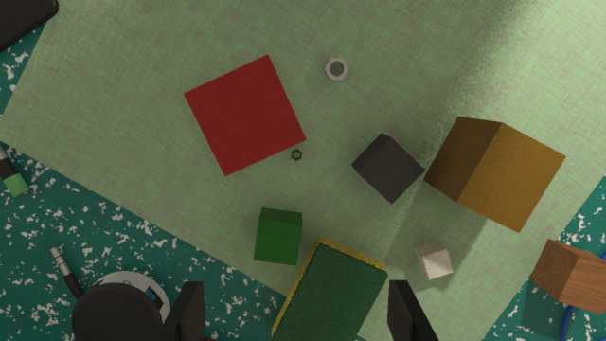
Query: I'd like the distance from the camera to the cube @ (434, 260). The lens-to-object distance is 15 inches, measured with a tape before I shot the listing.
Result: 15 inches
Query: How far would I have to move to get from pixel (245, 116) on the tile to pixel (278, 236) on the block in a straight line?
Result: approximately 4.4 inches
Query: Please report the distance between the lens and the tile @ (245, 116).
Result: approximately 14.7 inches
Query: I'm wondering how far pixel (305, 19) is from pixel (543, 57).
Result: approximately 8.7 inches
